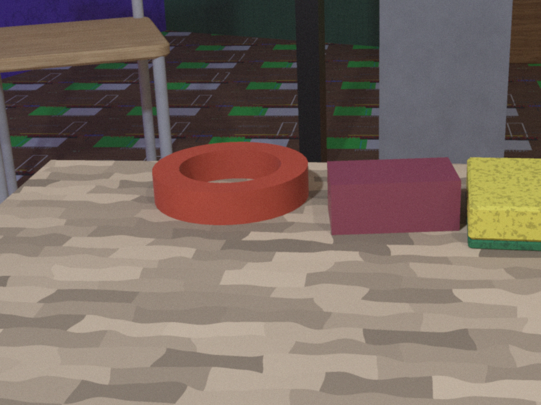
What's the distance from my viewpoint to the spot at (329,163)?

63.4 cm from the camera.

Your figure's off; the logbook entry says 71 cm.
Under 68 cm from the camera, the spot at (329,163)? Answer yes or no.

no

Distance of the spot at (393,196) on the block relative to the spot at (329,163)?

6.7 cm

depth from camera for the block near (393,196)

66.6 cm from the camera.

